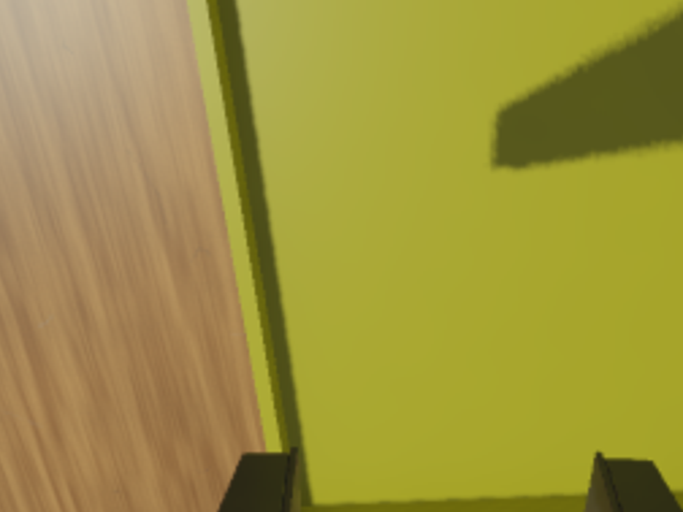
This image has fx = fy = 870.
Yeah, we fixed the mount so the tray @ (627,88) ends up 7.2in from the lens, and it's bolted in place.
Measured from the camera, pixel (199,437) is 9.6in away.
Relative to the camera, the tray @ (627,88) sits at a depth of 7.2in.
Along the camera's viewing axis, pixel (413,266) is 8.2in out.
